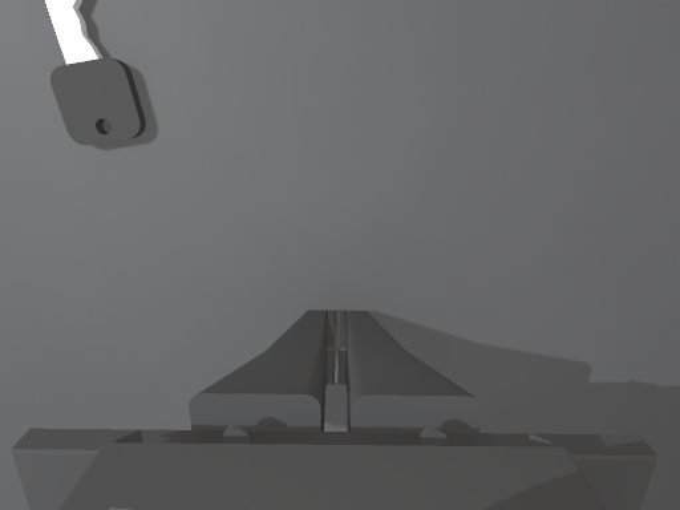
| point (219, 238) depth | 12.5 cm. |
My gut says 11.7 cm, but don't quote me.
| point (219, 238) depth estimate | 12.5 cm. |
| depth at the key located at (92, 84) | 10.8 cm. |
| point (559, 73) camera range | 11 cm. |
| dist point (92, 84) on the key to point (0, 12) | 2.8 cm. |
